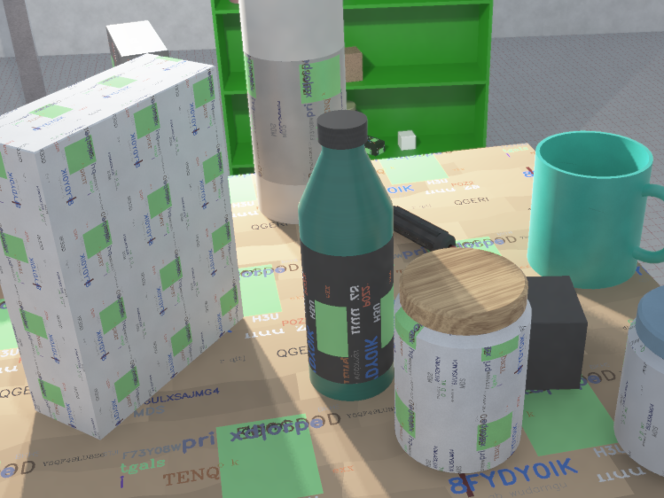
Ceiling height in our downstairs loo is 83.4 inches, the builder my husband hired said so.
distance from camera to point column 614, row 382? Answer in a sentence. The camera is separated from point column 614, row 382 by 23.4 inches.
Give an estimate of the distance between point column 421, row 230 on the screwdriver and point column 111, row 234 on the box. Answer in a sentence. Between point column 421, row 230 on the screwdriver and point column 111, row 234 on the box, the distance is 12 inches.
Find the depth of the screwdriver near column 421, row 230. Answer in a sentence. In camera coordinates, the screwdriver near column 421, row 230 has a depth of 29.6 inches.
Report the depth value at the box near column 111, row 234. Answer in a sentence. Relative to the camera, the box near column 111, row 234 sits at a depth of 20.9 inches.
